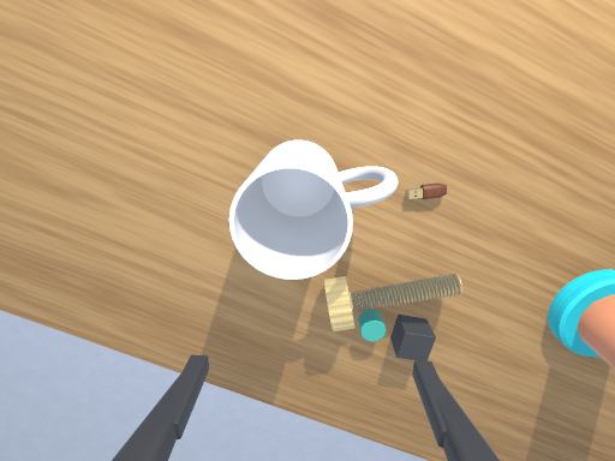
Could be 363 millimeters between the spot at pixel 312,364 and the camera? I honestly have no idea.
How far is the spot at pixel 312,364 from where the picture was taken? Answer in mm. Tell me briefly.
I'd say 373 millimeters.
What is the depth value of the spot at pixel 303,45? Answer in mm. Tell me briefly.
Somewhere near 263 millimeters.
